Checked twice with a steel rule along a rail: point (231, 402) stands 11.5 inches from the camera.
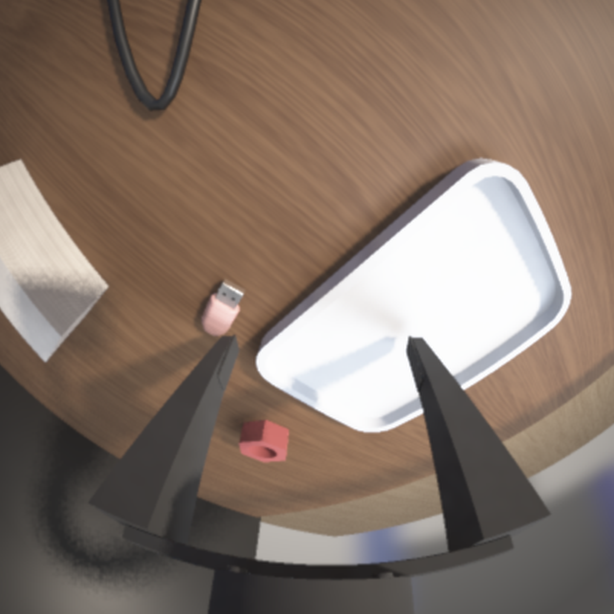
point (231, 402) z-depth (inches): 11.5
